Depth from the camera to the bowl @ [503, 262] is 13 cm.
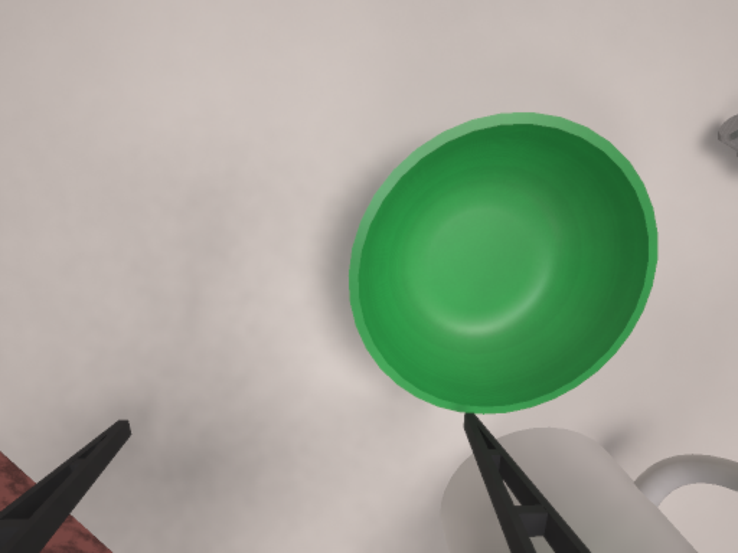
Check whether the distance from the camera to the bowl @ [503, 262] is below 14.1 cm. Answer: Yes
